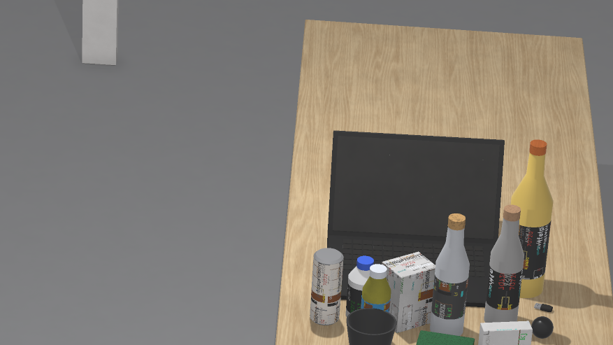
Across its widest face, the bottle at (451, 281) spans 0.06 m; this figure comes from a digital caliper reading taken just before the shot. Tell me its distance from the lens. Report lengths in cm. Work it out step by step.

Physical span = 6.0 cm, as given
Edges: (434, 272), (468, 275)
Span in pixels = sqrt((468 - 434)^2 + (275 - 272)^2) = 34 px
Focal length ≈ 2620 px
Depth = focal length * physical span / span in pixels = 2620 * 6.0 / 34 = 462.4 cm
